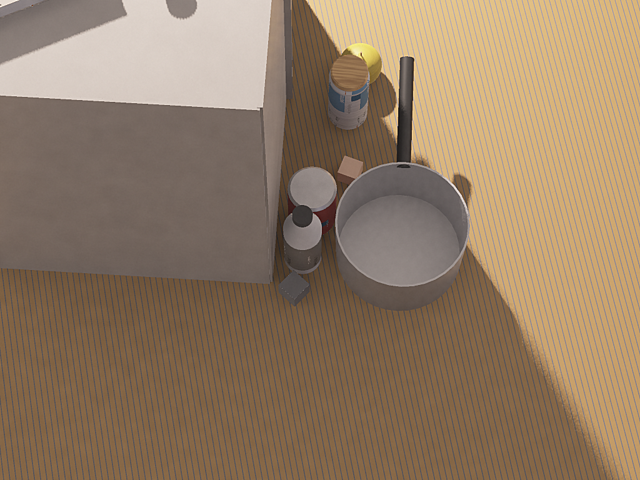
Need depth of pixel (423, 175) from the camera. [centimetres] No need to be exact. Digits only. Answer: 256
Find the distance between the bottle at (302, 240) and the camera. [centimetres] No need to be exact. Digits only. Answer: 248
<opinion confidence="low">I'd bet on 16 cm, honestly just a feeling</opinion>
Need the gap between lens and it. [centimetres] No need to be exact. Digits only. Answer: 248
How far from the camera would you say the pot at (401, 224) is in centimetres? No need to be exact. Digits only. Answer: 262
